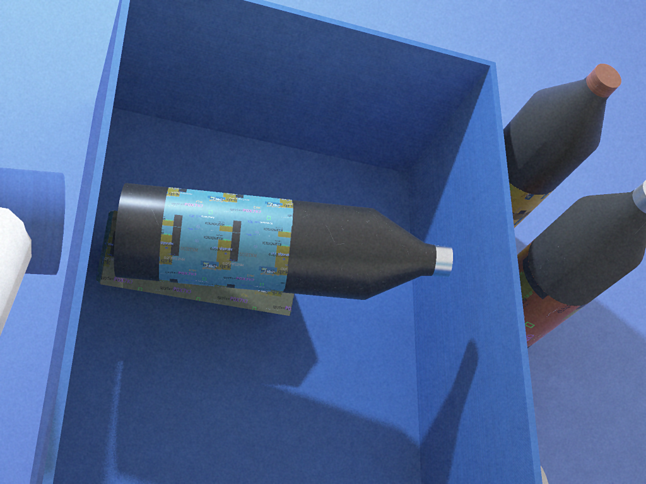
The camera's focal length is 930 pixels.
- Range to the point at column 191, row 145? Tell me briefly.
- Estimated at 109 cm.
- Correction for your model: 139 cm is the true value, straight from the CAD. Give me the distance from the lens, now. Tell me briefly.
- 139 cm from the camera.
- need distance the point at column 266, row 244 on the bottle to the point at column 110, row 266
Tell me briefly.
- 21.9 cm
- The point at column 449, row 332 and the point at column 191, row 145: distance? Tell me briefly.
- 47.2 cm
